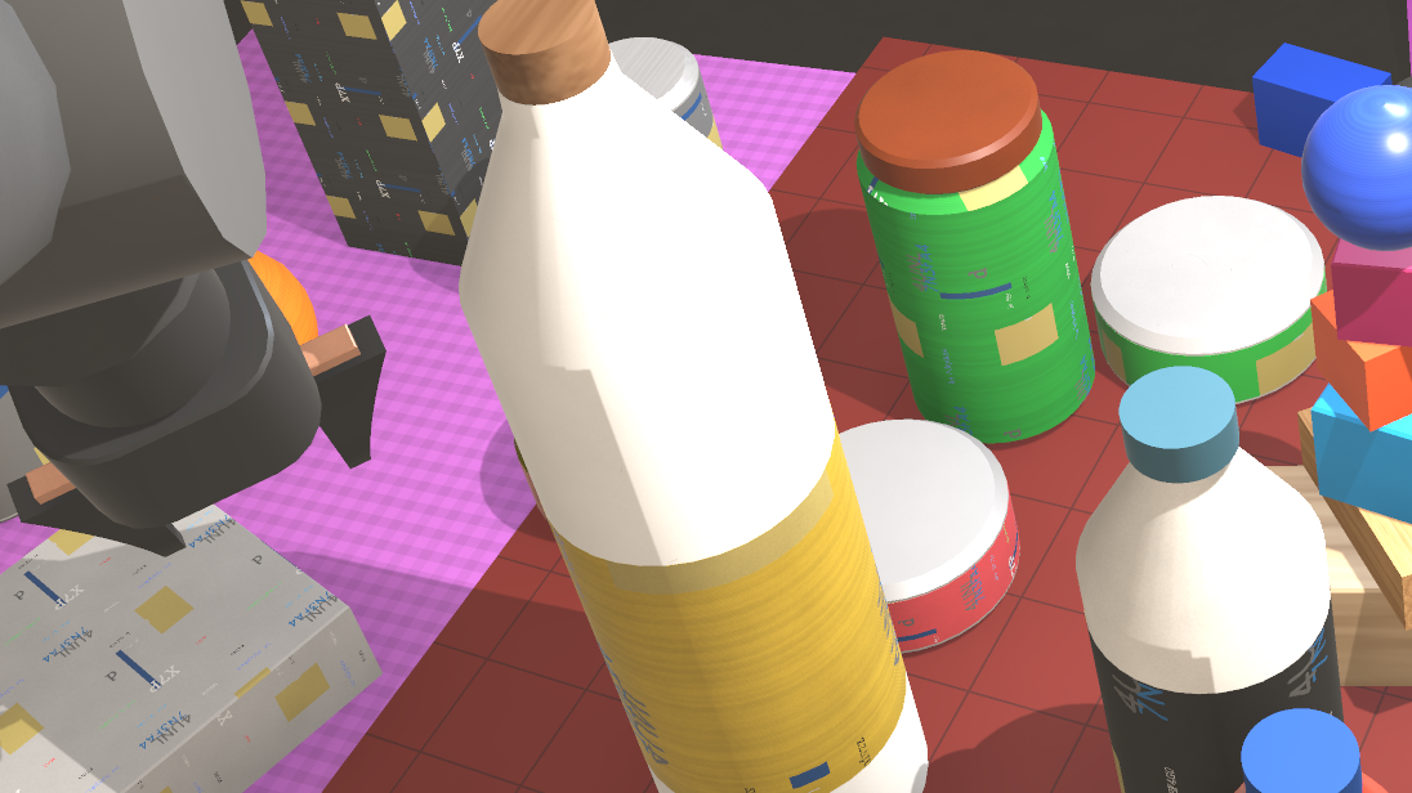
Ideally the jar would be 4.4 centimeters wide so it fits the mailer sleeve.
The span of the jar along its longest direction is 14.5 centimeters.
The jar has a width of 6.7 centimeters.
